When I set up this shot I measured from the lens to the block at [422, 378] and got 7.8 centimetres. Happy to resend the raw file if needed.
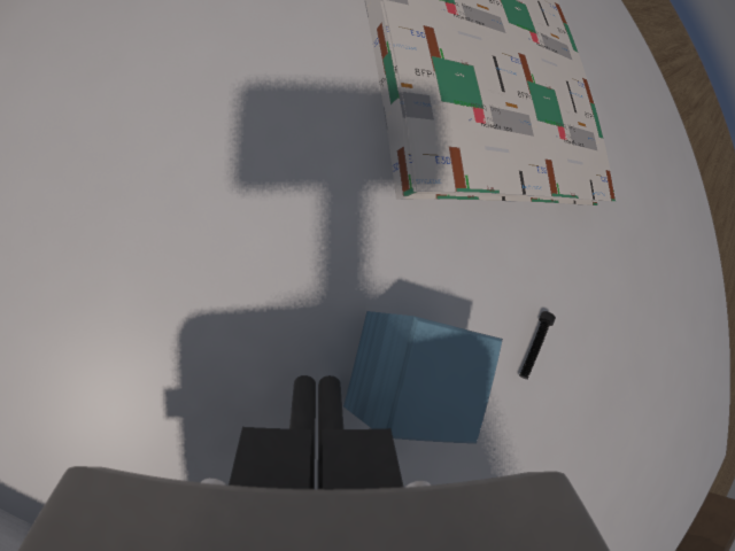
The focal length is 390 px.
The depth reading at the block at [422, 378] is 7.8 centimetres.
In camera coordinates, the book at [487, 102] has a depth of 11 centimetres.
